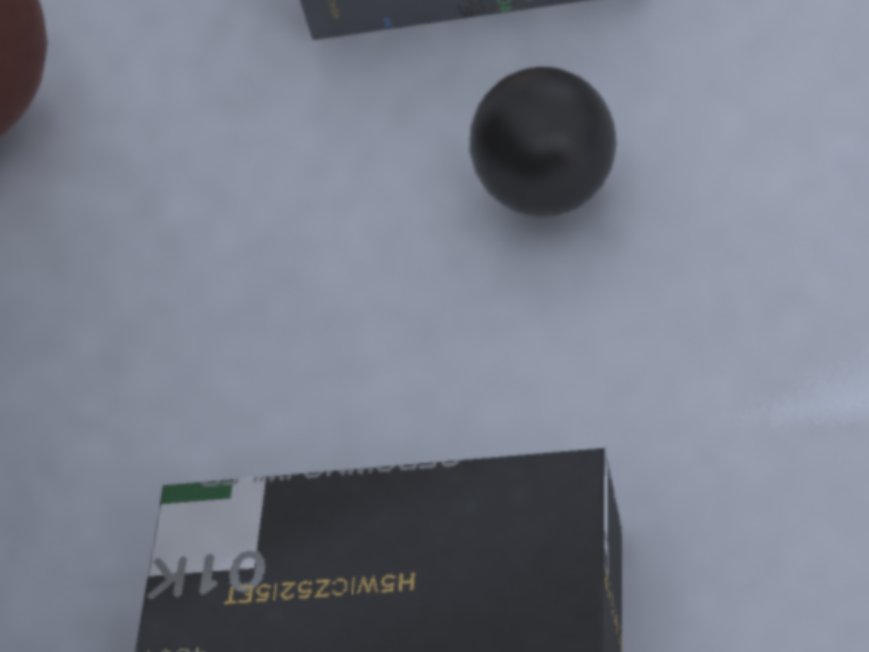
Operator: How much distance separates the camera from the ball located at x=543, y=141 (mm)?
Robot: about 429mm
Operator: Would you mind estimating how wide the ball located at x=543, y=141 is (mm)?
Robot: about 31mm
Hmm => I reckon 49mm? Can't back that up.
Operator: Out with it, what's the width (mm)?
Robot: about 31mm
